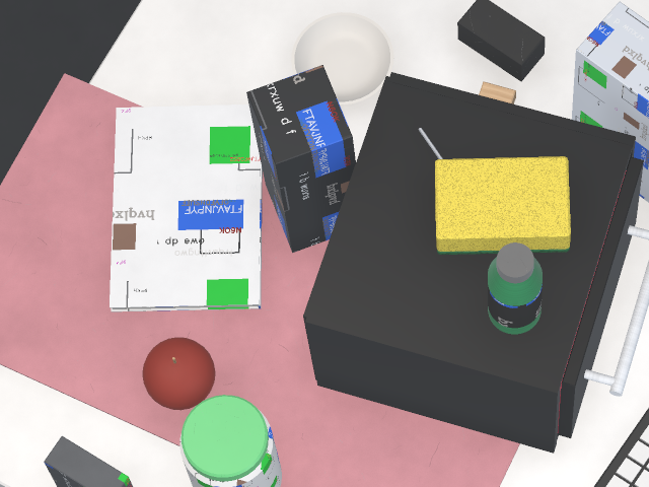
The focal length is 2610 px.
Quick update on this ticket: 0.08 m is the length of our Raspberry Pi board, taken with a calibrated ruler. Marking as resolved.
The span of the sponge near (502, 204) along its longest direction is 0.11 m.
